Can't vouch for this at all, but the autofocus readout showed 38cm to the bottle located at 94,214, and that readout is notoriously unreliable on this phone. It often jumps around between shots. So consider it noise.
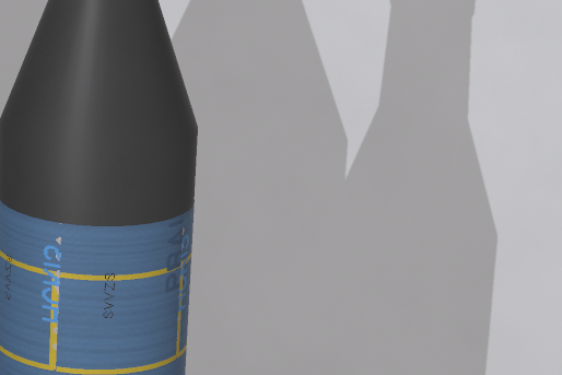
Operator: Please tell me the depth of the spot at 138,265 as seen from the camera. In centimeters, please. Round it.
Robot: 74cm
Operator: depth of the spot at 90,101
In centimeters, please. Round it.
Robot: 72cm
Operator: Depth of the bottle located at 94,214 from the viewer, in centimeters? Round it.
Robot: 73cm
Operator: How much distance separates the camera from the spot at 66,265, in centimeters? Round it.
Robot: 73cm
